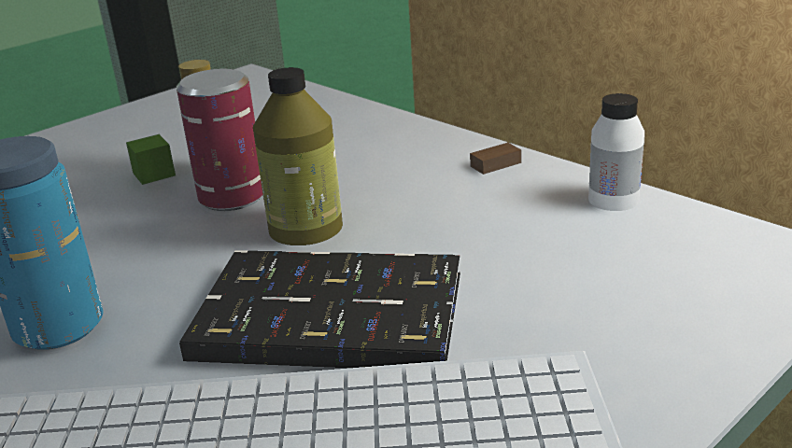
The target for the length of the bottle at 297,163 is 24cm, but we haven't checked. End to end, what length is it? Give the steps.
Distance ≈ 73.0 cm
Edges: (284, 68), (309, 244)
Span in the image = √((309 − 284)² + (244 − 68)²) = 178 px
Focal length ≈ 860 px
Physical span = distance × span in the image ÷ focal length = 73.0 × 178 ÷ 860 = 15.1 cm
